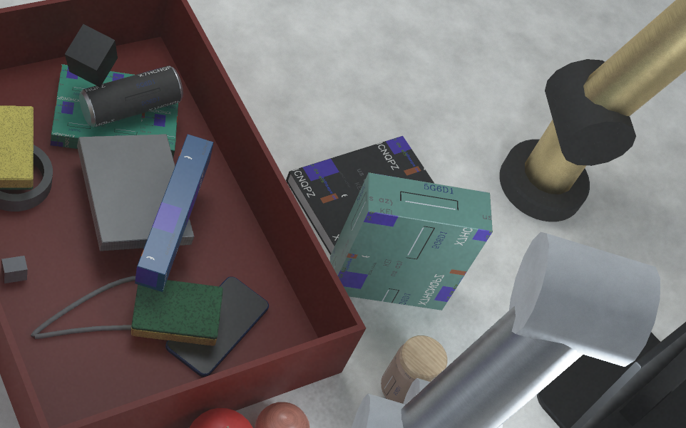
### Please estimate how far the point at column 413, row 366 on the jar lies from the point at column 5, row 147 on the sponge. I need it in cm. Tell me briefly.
Looks like 58.8 centimetres.

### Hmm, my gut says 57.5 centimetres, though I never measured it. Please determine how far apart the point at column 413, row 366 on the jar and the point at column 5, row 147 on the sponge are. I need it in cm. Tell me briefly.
Approximately 58.8 centimetres.

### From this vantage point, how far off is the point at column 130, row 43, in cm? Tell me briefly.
Depth: 173.8 centimetres.

